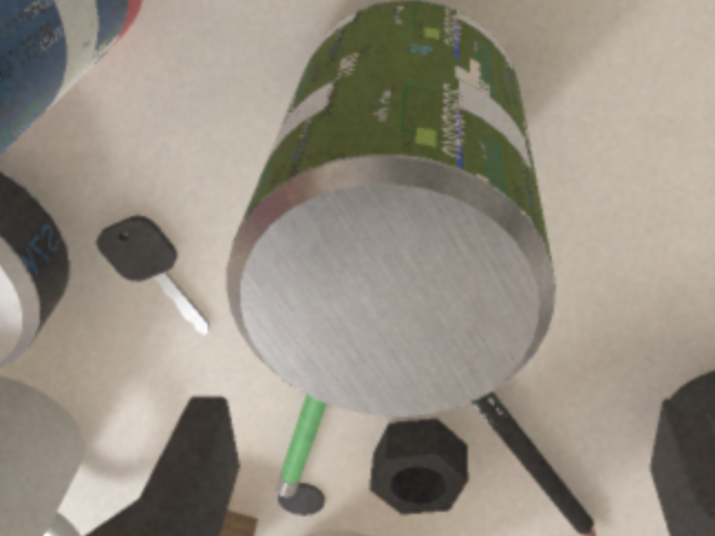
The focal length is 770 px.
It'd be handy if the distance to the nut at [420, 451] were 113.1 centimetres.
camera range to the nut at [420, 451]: 33.8 centimetres.
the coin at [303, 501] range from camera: 39.1 centimetres.
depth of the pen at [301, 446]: 35.5 centimetres.
